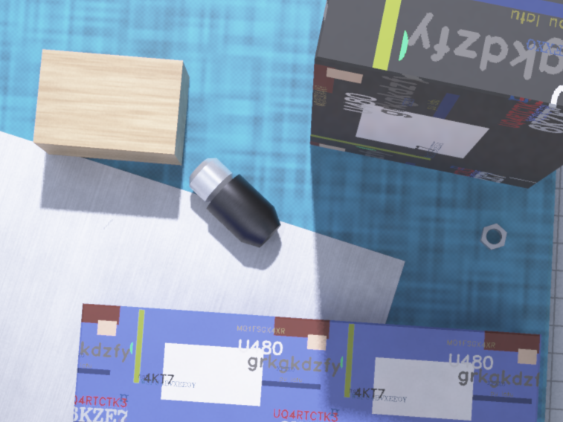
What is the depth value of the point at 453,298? Around 57.6 centimeters.
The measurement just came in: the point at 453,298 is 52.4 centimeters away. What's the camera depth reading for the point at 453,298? 52.4 centimeters.
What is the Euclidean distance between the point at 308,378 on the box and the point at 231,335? I get 3.1 centimeters.
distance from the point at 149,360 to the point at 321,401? 6.2 centimeters
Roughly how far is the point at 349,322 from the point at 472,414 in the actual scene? Straight line: 5.4 centimeters.
